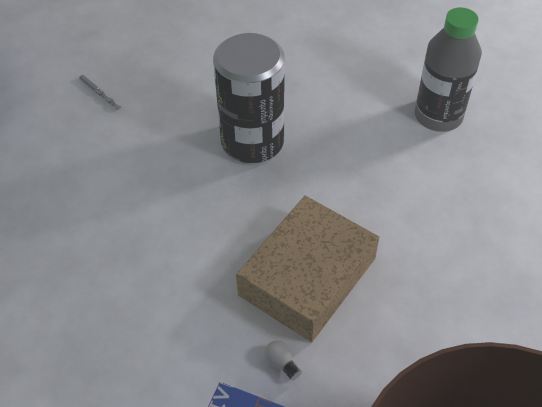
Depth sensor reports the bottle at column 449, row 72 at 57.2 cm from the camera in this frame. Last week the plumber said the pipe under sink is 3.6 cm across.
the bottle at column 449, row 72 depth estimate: 57.2 cm
